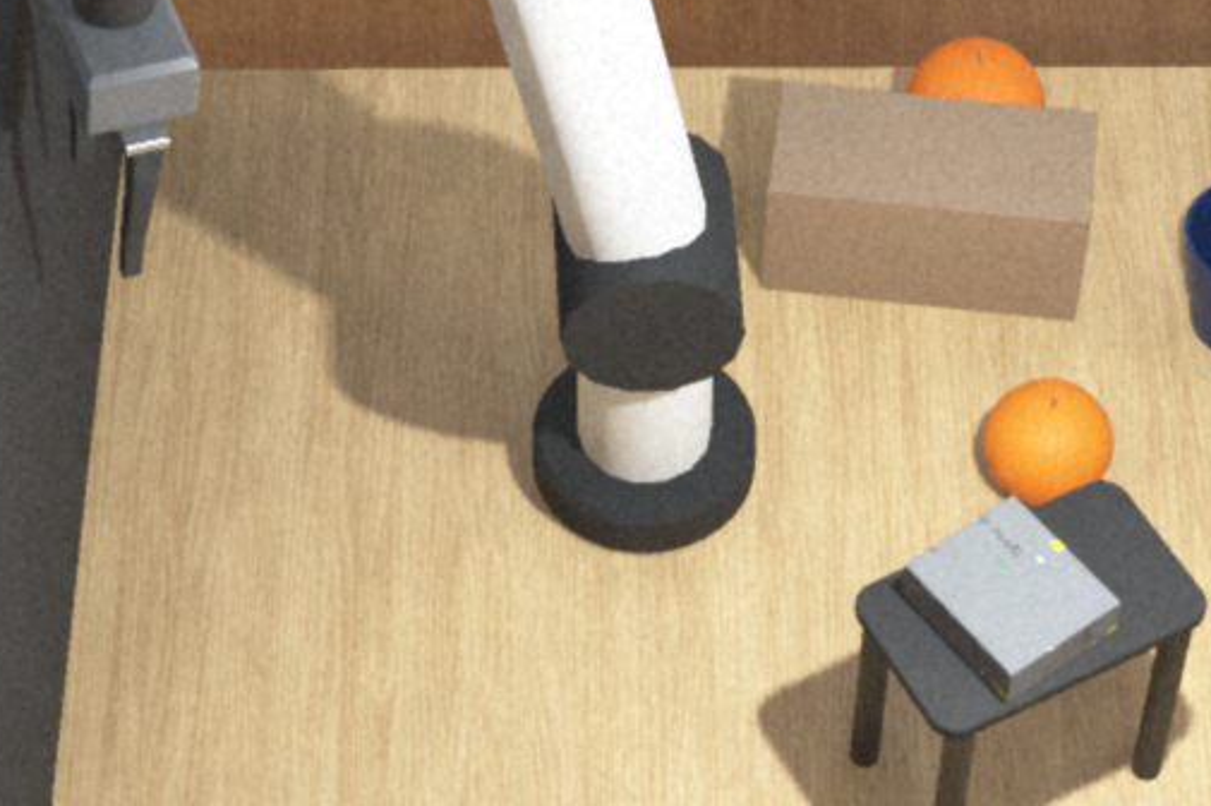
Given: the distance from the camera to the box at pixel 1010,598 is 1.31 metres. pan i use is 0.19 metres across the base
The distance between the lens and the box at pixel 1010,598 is 1.31 metres.
